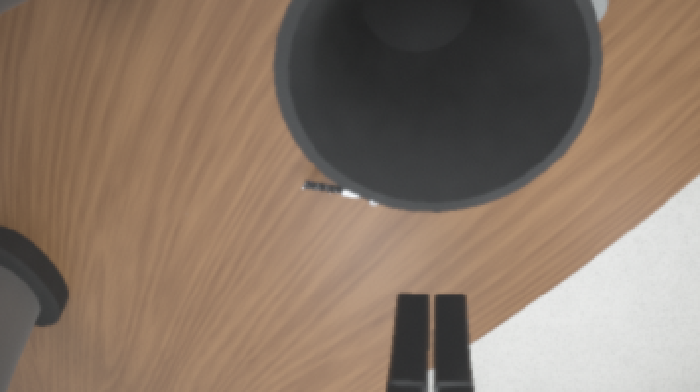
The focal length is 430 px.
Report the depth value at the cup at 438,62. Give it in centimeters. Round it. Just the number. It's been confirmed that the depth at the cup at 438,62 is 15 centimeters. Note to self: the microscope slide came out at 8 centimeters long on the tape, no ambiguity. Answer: 15
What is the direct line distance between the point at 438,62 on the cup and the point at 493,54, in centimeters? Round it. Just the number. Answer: 3
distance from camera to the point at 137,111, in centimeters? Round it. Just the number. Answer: 19
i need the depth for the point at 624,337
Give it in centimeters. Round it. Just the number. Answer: 141
